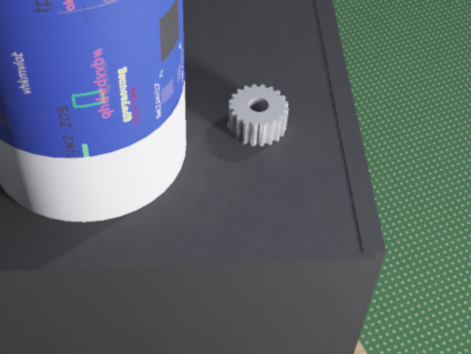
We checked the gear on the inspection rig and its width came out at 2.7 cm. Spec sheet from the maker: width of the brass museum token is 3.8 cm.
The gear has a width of 2.7 cm.
